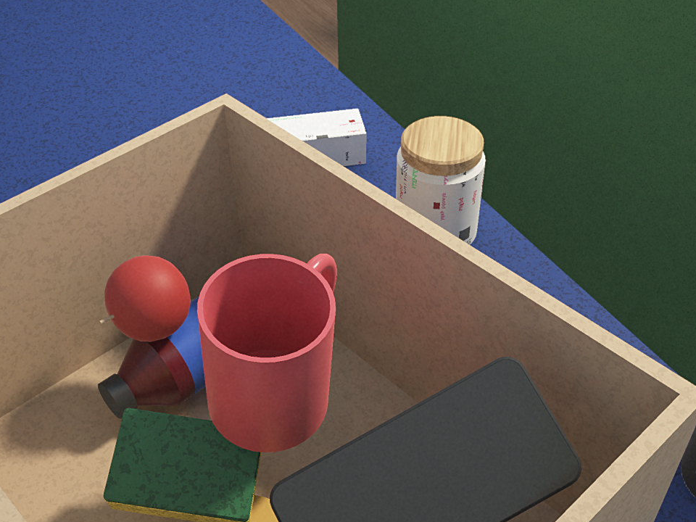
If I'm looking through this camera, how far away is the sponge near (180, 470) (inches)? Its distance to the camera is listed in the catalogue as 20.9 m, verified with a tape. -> About 20.9 inches, going by the photo. Is 20.9 m a typo?
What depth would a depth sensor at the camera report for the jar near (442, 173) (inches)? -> approximately 28 inches
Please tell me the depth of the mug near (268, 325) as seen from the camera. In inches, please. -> approximately 22.1 inches
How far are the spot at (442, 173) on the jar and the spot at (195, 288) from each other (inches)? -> approximately 8.9 inches
